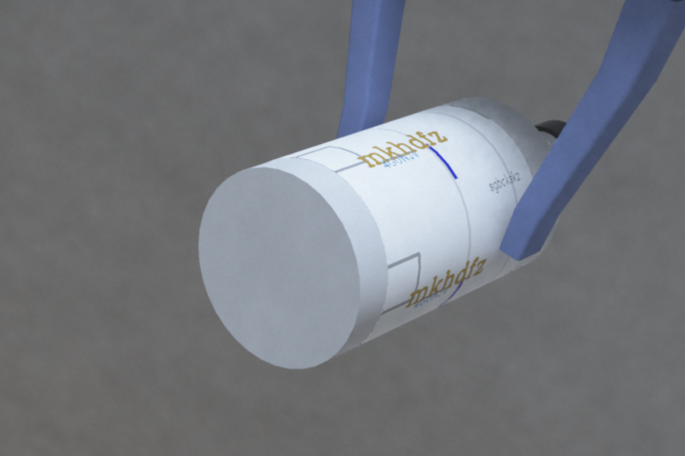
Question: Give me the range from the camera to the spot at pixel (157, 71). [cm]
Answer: 105.7

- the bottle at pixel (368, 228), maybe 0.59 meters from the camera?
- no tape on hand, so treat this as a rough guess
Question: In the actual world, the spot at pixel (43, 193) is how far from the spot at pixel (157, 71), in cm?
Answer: 19.8

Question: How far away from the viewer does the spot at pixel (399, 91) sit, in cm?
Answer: 98

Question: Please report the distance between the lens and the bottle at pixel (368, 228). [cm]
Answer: 55.9

